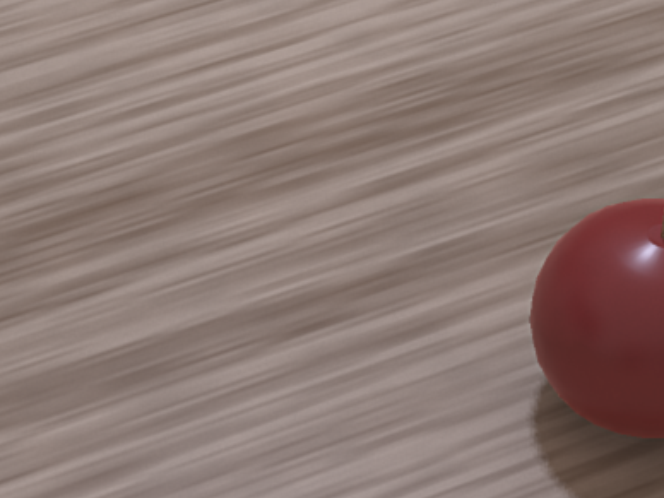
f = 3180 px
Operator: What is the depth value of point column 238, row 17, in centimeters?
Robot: About 107.9 centimeters
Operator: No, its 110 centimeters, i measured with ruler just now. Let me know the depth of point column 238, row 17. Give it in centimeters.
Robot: 110 centimeters
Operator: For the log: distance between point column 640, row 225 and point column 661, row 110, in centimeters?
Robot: About 14.8 centimeters
